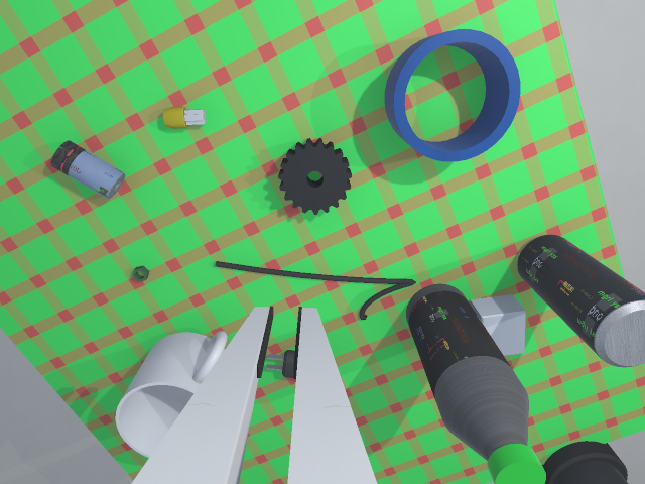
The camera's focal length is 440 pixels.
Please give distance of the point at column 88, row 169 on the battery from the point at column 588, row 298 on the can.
39.7 centimetres.

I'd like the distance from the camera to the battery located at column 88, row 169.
36 centimetres.

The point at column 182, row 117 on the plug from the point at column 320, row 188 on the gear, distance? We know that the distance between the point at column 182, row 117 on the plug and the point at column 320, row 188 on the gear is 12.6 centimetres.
12.6 centimetres.

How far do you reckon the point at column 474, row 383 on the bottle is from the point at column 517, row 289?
16.7 centimetres.

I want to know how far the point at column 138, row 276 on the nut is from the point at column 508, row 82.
35.9 centimetres.

